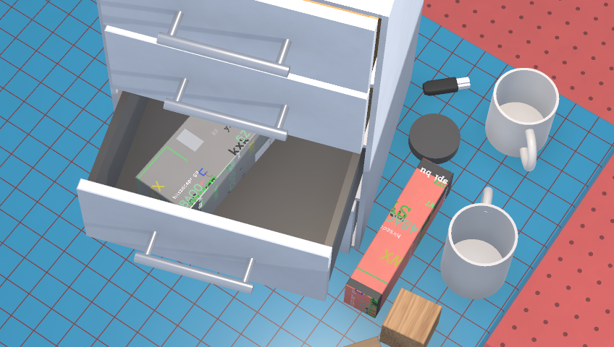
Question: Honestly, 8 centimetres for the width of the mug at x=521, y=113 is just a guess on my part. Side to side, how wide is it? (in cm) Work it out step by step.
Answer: Distance ≈ 187.7 cm
Endpoints: (489, 106), (550, 126)
Apparent size = √((550 - 489)² + (126 - 106)²) = 64 px
Focal length ≈ 1670 px
Actual size = distance × apparent size / focal length = 187.7 × 64 / 1670 = 7.2 cm
